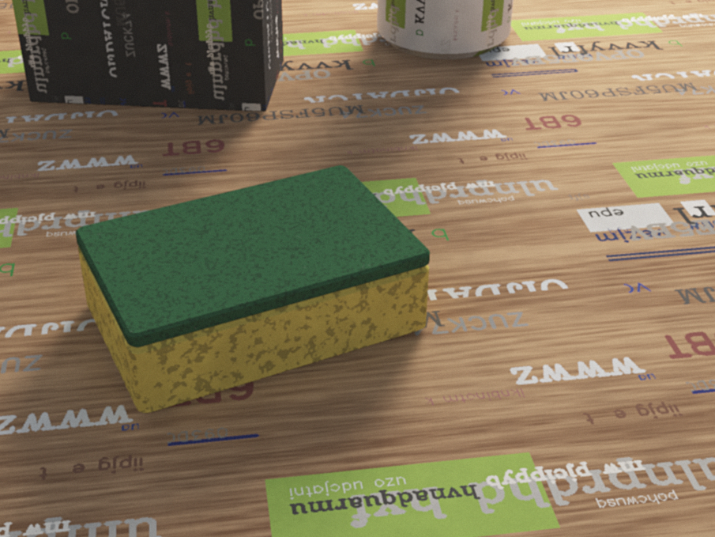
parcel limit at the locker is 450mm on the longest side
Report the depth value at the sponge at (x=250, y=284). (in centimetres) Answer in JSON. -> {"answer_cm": 36.6}
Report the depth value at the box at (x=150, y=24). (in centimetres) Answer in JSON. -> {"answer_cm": 53.1}
